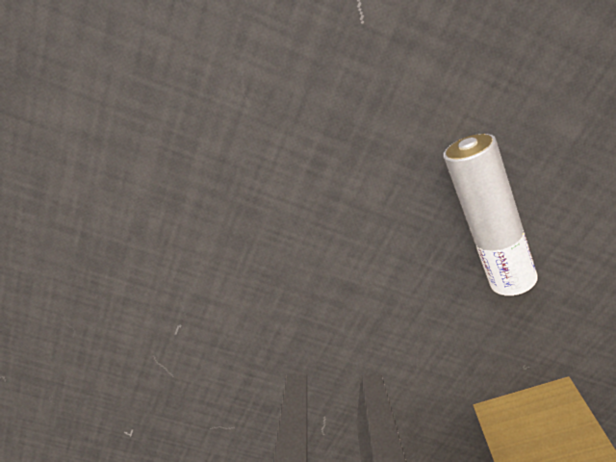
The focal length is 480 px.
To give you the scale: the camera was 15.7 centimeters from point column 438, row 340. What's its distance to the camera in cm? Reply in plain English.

Along the camera's viewing axis, point column 438, row 340 is 15.7 centimeters out.

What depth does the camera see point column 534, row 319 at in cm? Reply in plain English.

Point column 534, row 319 sits 15.3 centimeters from the camera.

